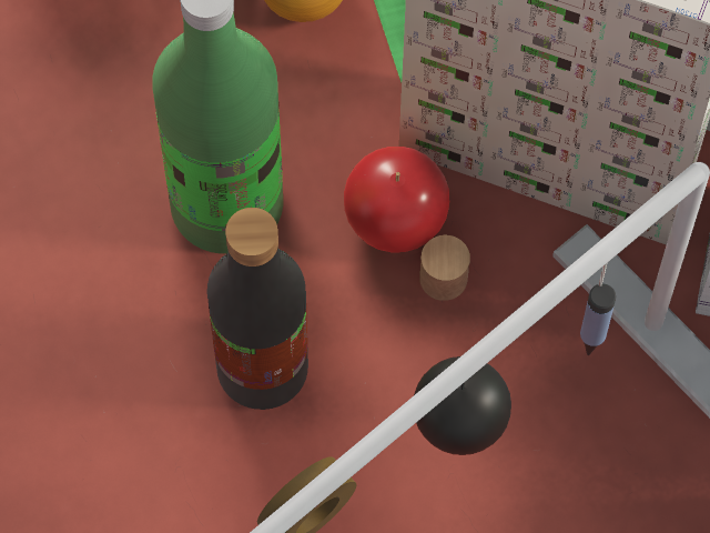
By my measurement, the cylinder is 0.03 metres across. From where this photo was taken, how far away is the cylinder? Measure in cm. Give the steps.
Physical span = 3.0 cm (given)
Edges: (420, 265), (468, 270)
Span in the image = √((468 − 420)² + (270 − 265)²) = 48 px
Focal length ≈ 2750 px
Depth = focal length × physical span / span in the image = 2750 × 3.0 / 48 = 171.9 cm
